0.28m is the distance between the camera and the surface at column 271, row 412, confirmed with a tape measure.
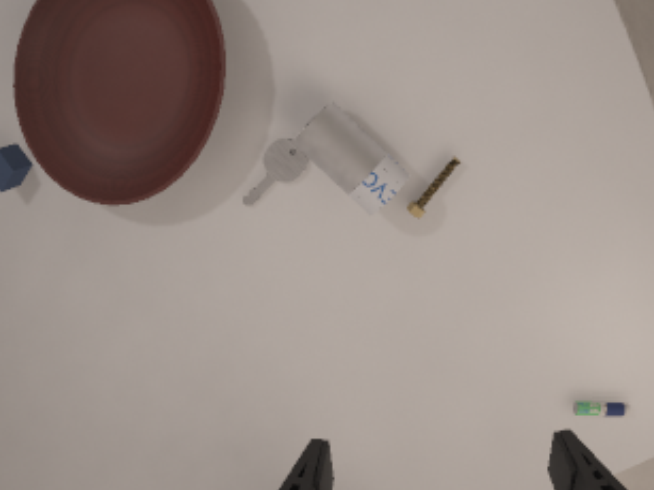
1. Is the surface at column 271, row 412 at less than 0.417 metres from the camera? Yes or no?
yes
